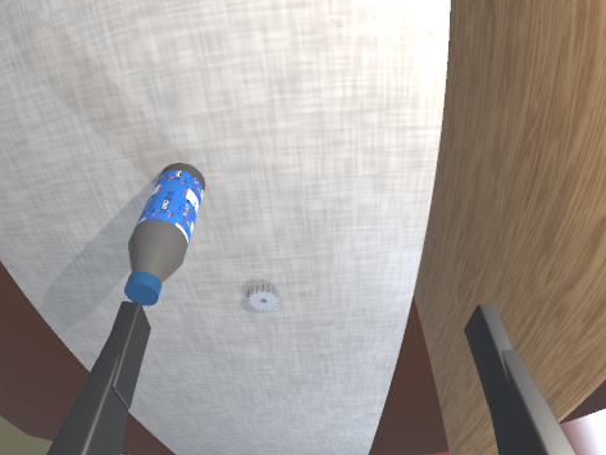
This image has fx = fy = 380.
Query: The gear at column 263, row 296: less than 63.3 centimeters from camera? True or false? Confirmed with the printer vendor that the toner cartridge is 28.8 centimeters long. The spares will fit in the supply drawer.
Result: true
